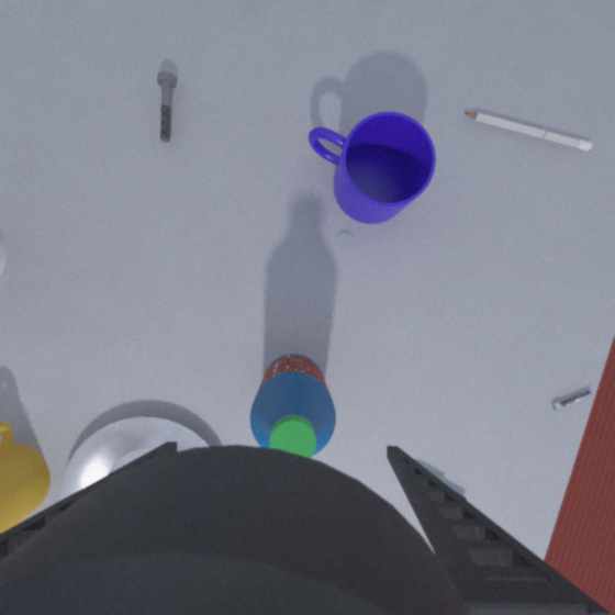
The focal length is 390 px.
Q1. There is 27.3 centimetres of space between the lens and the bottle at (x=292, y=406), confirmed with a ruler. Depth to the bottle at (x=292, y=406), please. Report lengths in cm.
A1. The depth is 27.3 centimetres.

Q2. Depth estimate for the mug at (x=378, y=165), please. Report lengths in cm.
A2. The depth is 41.8 centimetres.

